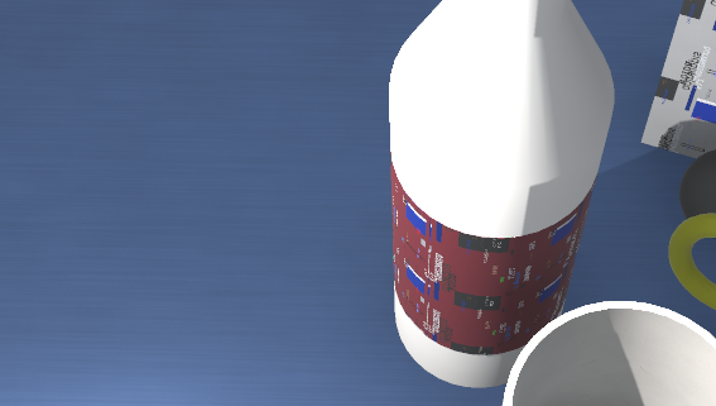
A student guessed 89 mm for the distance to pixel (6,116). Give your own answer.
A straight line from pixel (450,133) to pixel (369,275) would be 208 mm long.
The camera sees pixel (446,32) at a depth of 402 mm.
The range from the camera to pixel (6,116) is 662 mm.
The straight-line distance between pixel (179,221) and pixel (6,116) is 109 mm.
